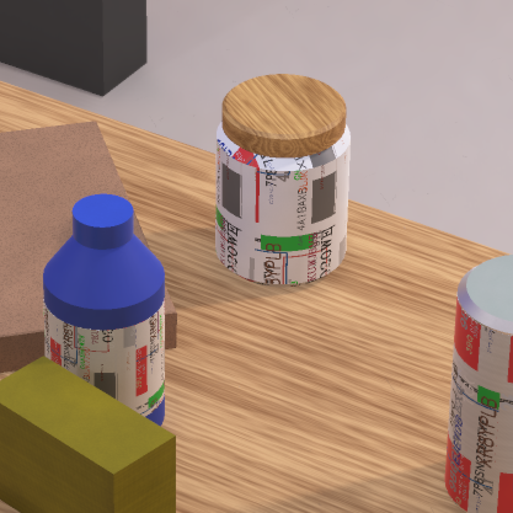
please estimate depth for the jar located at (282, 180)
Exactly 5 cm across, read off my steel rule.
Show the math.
Actual span ≈ 5.0 cm (from the question)
Opposite edges: (217, 178), (348, 181)
Span in pixels = √((348 - 217)² + (181 - 178)²) = 131 px
Focal length ≈ 2860 px
Depth = focal length · actual span / span in pixels = 2860 · 5.0 / 131 = 109.2 cm
